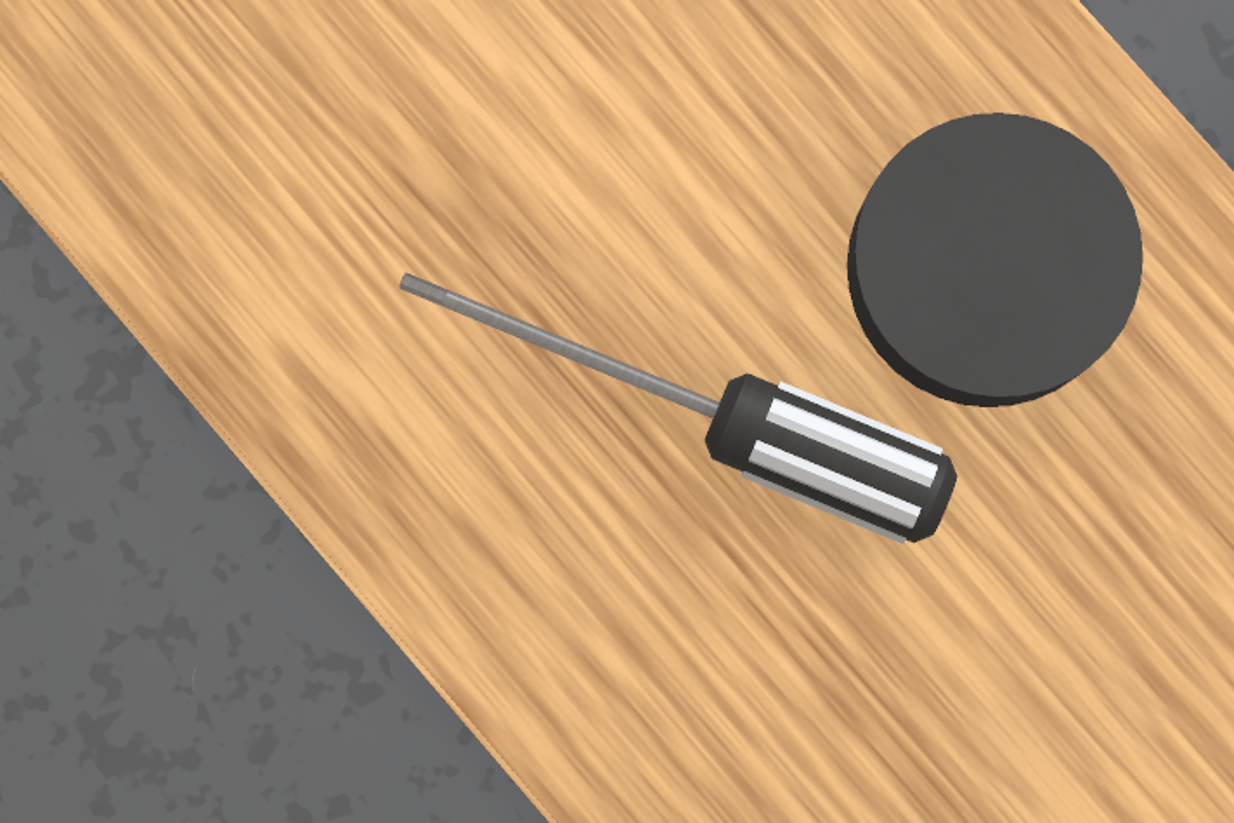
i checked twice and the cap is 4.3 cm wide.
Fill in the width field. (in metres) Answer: 0.043 metres.
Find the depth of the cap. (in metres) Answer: Roughly 0.534 metres.
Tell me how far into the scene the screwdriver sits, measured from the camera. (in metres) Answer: Roughly 0.53 metres.
